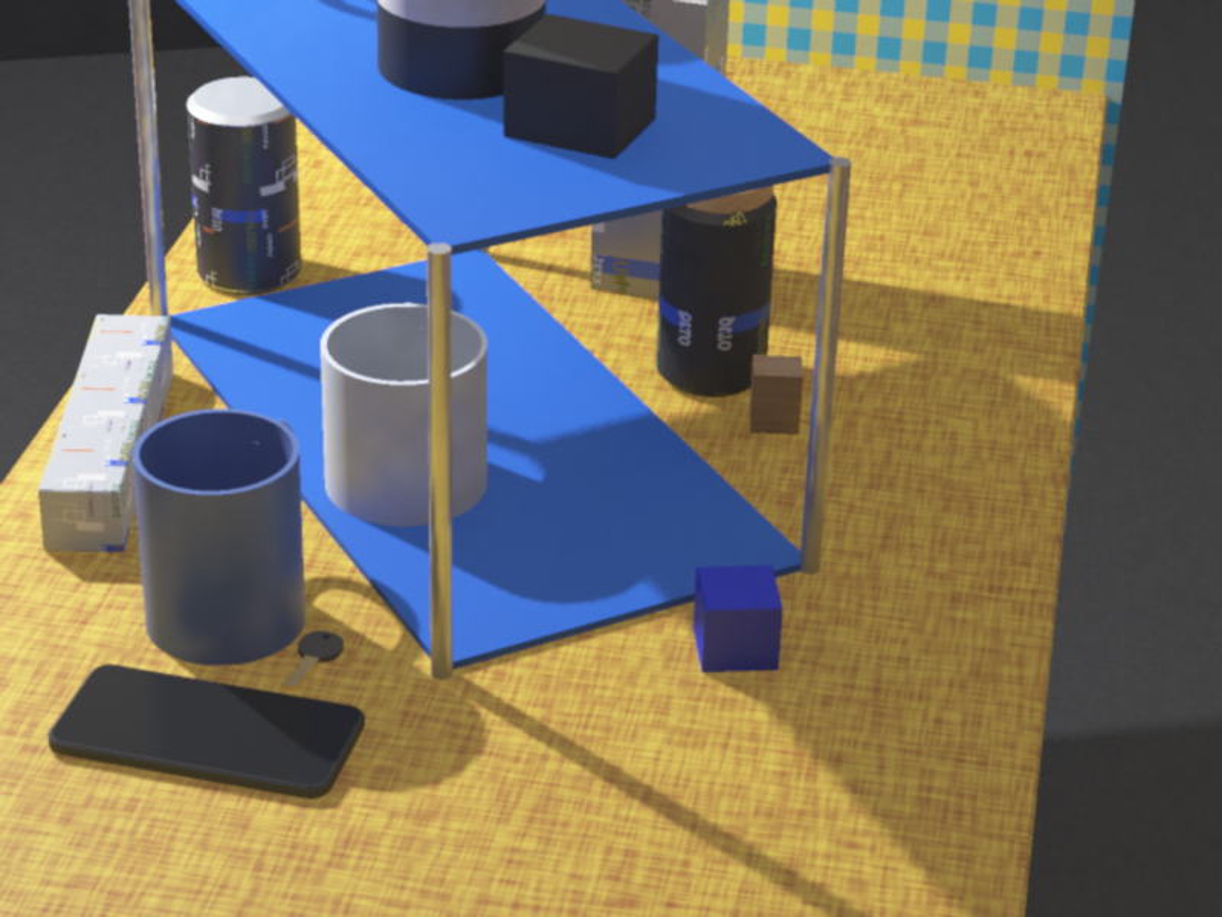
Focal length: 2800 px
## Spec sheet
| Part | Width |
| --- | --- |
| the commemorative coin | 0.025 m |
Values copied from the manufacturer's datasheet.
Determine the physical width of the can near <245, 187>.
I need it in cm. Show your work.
Distance from the camera ≈ 172.6 cm
Edges: (193, 188), (299, 184)
Apparent size = √((299 − 193)² + (188 − 184)²) = 106 px
Real size = distance from the camera × apparent size ÷ focal length = 172.6 × 106 ÷ 2800 = 6.5 cm
